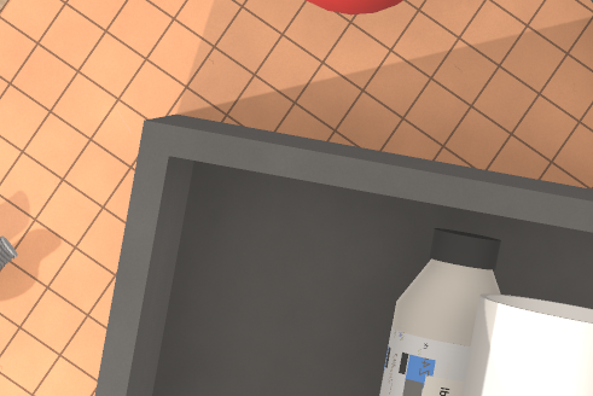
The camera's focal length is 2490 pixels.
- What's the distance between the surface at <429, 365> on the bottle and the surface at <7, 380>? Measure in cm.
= 19.7
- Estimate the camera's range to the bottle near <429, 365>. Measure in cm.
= 107.3
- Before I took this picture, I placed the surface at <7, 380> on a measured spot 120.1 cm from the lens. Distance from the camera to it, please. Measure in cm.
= 120.1
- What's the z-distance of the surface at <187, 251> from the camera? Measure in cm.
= 119.3
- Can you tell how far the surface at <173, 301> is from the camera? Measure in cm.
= 119.4
